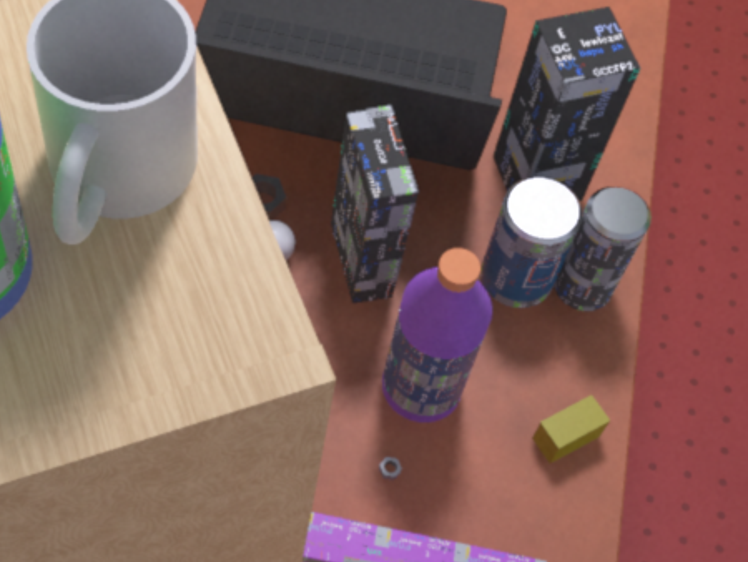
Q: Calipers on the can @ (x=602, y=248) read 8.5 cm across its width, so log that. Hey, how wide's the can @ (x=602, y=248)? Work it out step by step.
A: Actual size = 8.5 cm (from the question)
Answer: 8.5 cm
